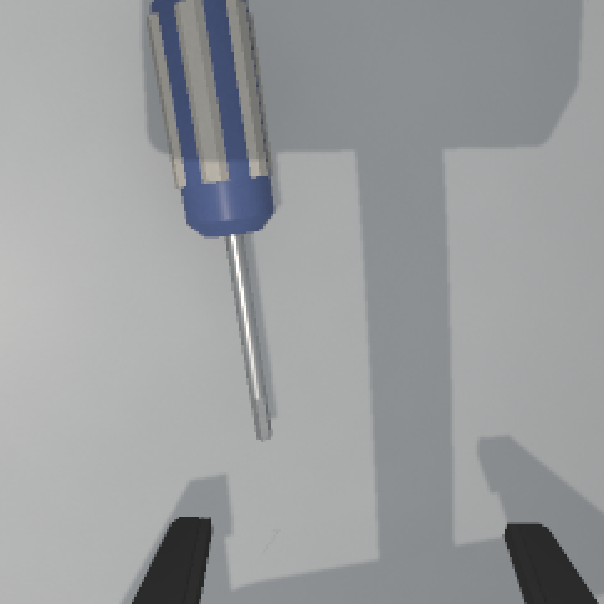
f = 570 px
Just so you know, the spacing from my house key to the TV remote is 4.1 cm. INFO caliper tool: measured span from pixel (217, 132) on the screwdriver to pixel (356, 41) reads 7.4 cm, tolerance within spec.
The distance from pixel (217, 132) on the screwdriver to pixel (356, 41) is 7.4 cm.
